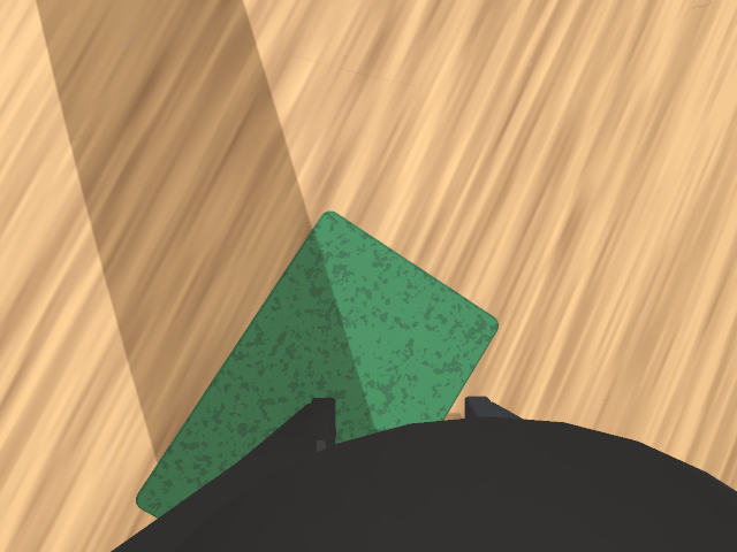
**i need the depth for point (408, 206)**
Depth: 17.6 centimetres.

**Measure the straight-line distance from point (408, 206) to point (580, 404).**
Around 11.8 centimetres.

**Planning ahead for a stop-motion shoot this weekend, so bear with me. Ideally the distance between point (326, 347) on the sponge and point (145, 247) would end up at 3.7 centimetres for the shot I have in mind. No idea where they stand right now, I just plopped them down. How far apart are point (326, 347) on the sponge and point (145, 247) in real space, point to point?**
That's roughly 8.7 centimetres.

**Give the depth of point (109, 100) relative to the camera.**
About 16.1 centimetres.

